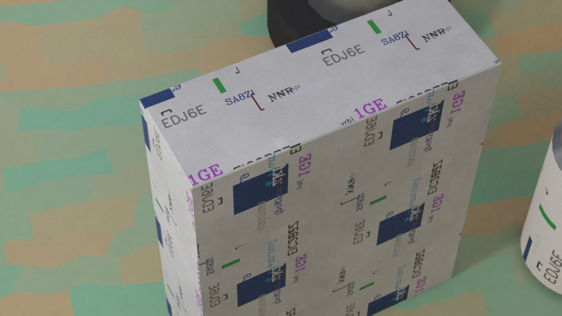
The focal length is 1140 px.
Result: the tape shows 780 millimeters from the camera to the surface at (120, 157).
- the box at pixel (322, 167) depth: 554 millimeters
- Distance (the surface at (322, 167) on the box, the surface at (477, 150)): 107 millimeters
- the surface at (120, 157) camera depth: 780 millimeters
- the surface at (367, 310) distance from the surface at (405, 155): 148 millimeters
